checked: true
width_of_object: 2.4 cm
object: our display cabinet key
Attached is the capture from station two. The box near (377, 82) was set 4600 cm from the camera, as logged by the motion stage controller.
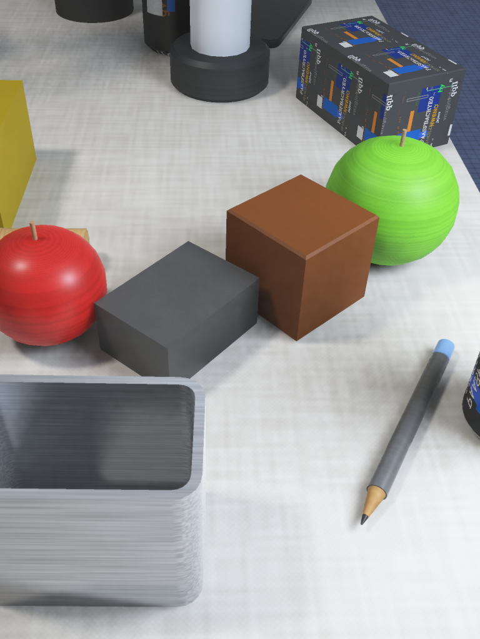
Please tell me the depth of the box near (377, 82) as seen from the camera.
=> 4600 cm can't be right. It looks like about 52 cm.
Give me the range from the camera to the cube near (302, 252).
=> Around 36 cm.
